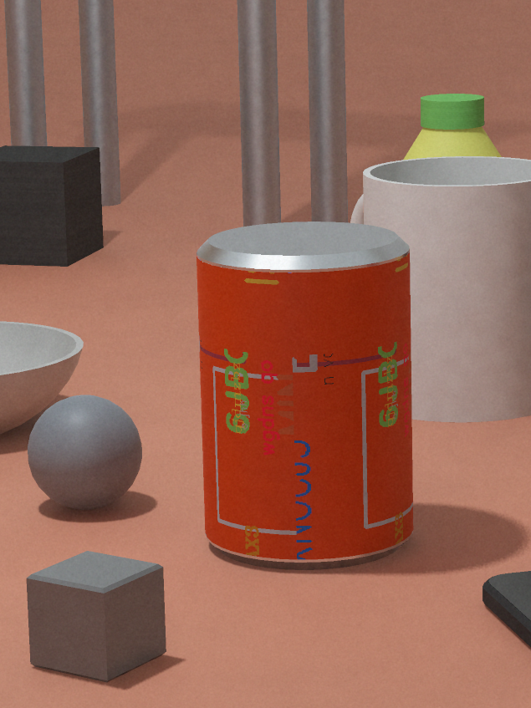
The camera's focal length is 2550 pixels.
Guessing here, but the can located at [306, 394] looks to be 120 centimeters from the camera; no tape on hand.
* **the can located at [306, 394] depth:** 85.8 centimeters
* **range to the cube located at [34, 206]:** 143 centimeters
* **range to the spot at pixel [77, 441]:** 93.3 centimeters
